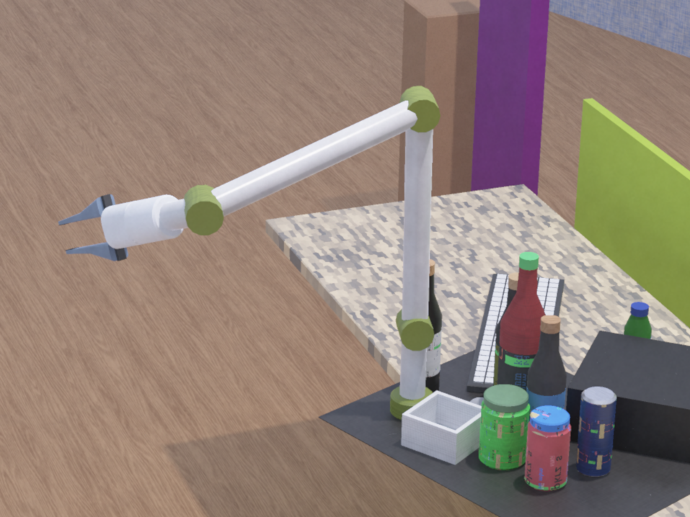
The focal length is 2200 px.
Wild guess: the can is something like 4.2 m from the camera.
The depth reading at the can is 3.3 m.
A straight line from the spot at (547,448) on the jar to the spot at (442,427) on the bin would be 0.2 m long.
